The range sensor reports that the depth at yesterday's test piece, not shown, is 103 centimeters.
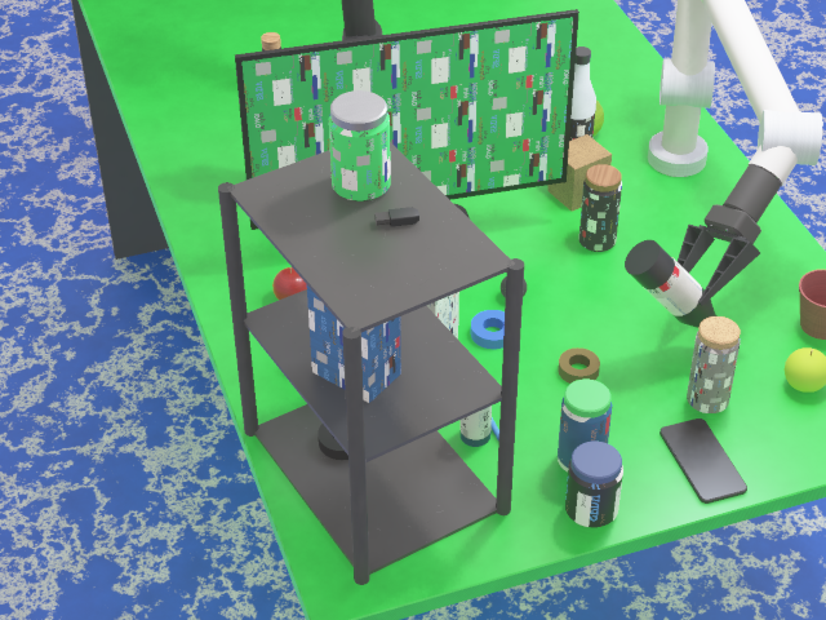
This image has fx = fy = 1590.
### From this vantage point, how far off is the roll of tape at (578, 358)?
241 centimeters

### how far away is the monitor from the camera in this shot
243 centimeters

